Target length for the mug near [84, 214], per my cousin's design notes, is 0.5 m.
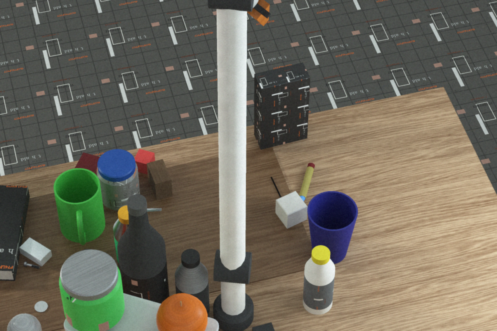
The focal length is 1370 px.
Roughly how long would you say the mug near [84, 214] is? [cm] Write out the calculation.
Distance from the camera: about 237.5 cm
Opposite edges: (73, 168), (86, 242)
Apparent span = sqrt((86 - 73)^2 + (242 - 168)^2) = 75 px
Actual span = distance from the camera * apparent span / focal length = 237.5 * 75 / 1370 = 13.0 cm
